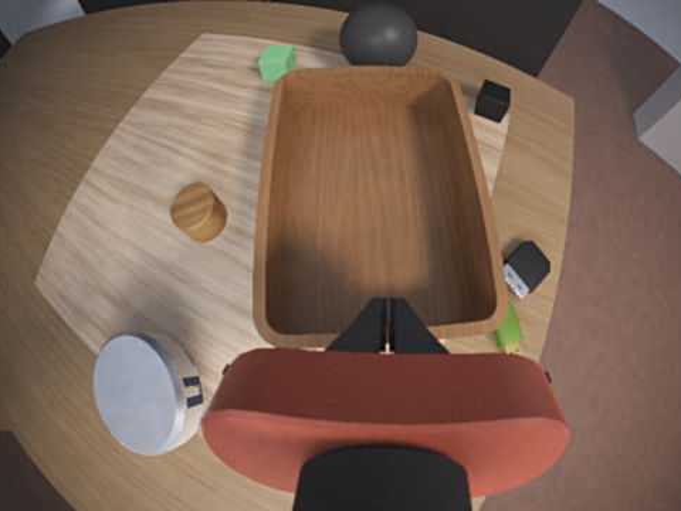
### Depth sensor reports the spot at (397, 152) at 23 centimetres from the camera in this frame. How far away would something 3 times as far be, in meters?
0.69

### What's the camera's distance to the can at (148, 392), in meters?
0.157

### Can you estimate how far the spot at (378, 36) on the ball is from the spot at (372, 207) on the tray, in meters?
0.14

